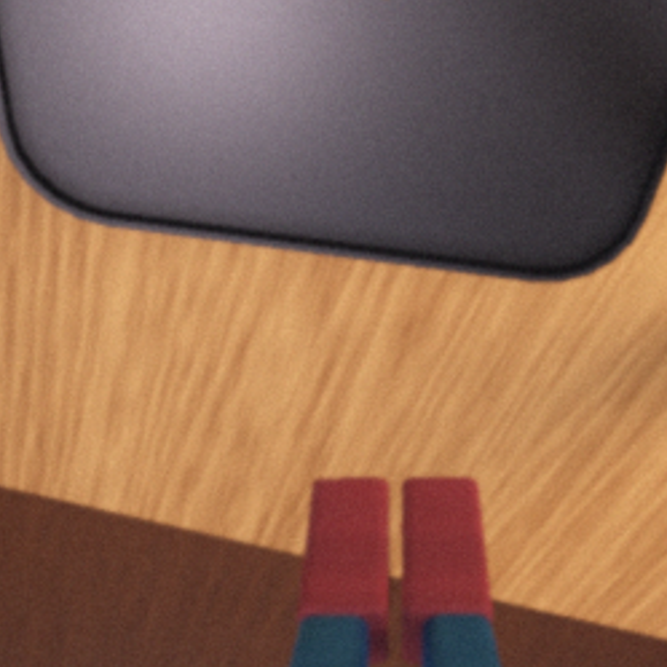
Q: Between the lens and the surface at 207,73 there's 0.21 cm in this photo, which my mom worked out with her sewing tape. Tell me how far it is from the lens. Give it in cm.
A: 0.21 cm can't be right. It looks like about 33.9 cm.
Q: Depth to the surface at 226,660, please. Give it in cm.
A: approx. 244 cm
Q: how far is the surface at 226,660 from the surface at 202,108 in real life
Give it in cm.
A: approx. 239 cm
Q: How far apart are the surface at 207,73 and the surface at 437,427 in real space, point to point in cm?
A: approx. 24.4 cm
